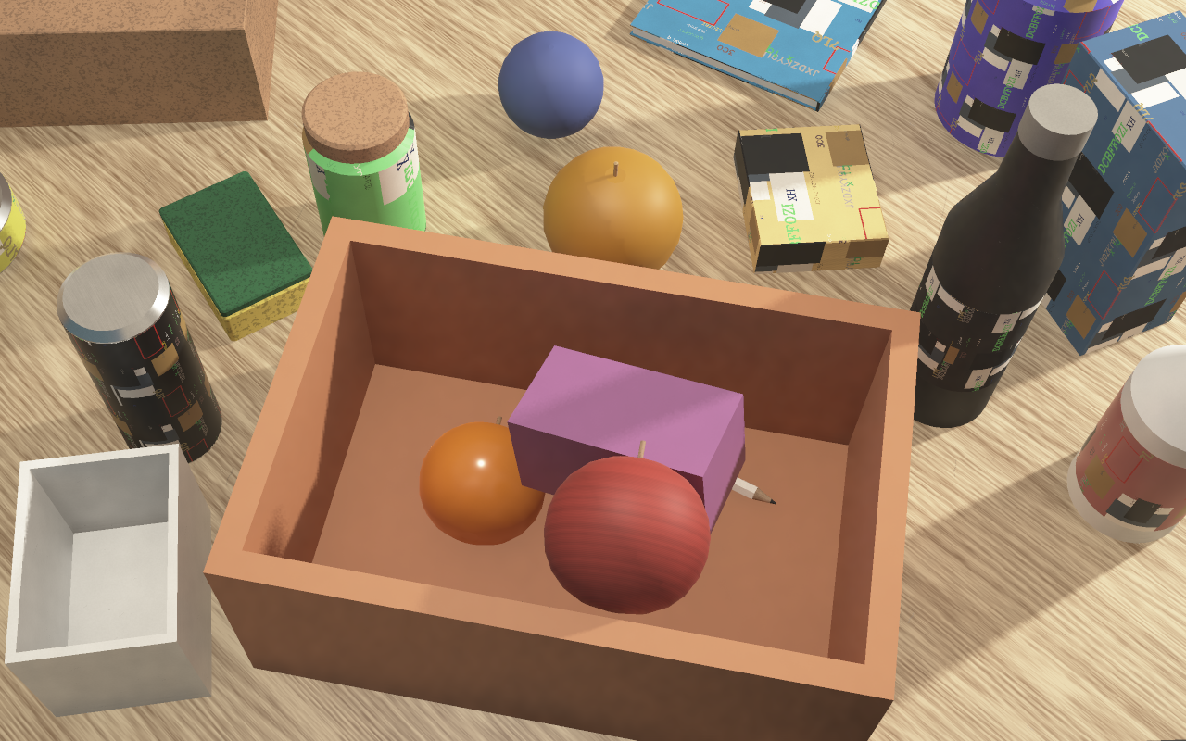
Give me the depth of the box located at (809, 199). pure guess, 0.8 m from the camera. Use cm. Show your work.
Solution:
Physical span ~ 8.2 cm
Edges: (741, 202), (877, 194)
Span in the image = sqrt((877 - 741)**2 + (202 - 194)**2) = 136 px
Focal length ~ 1380 px
Distance = focal length * physical span / span in the image = 1380 * 8.2 / 136 = 83.2 cm
